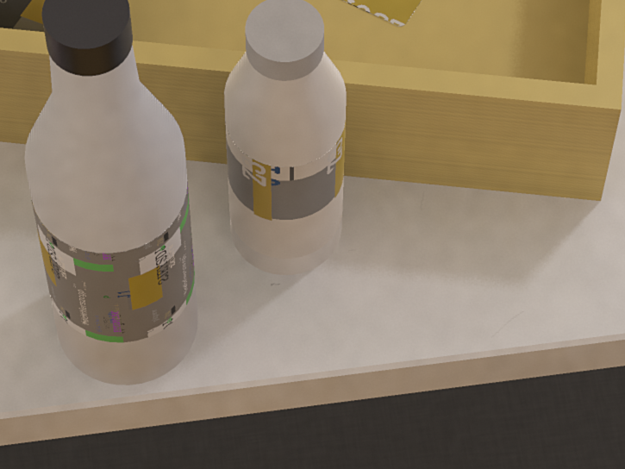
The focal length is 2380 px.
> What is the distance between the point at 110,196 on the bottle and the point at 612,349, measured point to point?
About 25.9 cm
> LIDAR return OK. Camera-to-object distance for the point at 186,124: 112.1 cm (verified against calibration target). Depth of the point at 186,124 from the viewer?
112.1 cm
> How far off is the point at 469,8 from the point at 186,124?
About 16.6 cm
